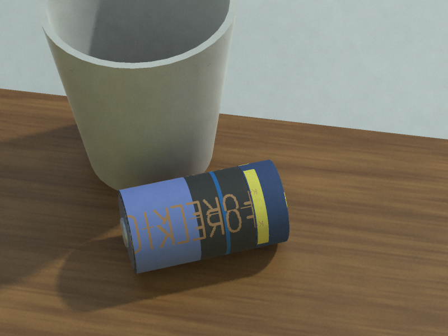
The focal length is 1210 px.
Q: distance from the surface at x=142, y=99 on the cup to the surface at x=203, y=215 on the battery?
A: 4.9 centimetres
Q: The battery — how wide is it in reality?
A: 3.2 centimetres
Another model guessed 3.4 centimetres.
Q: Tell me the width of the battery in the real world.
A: 3.2 centimetres
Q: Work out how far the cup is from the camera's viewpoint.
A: 45 centimetres
